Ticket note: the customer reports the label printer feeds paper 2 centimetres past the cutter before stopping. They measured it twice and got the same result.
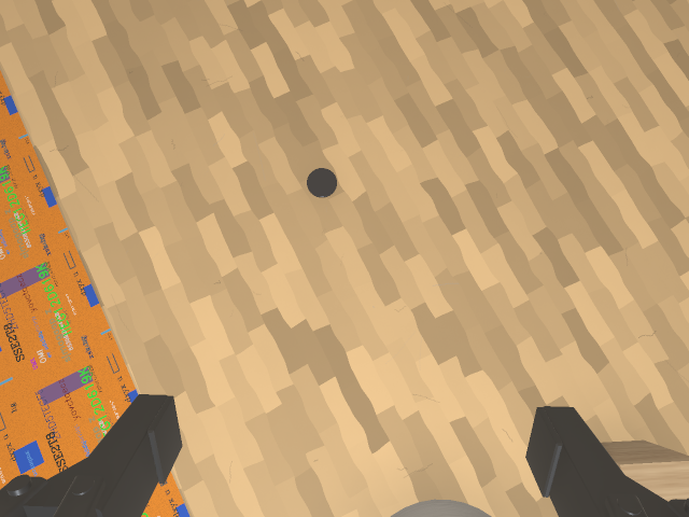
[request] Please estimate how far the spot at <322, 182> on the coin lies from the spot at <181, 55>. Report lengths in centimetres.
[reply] Just about 12.6 centimetres.
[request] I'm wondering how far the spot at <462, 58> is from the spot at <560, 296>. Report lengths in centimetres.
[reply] Approximately 16.3 centimetres.
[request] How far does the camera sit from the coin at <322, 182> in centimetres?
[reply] I'd say 26.6 centimetres.
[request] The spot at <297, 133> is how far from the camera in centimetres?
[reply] Somewhere near 27.3 centimetres.
